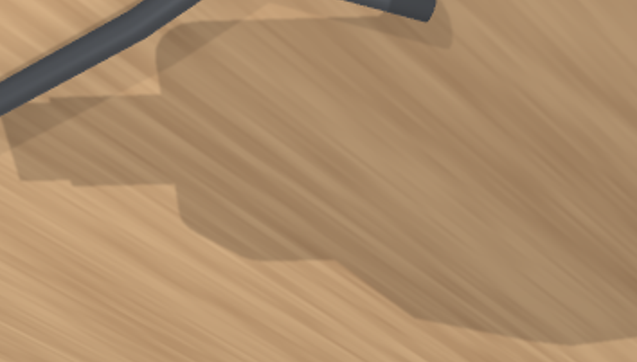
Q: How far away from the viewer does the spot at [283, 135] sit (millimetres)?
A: roughly 183 millimetres
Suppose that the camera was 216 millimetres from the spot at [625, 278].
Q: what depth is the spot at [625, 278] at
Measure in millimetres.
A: 216 millimetres
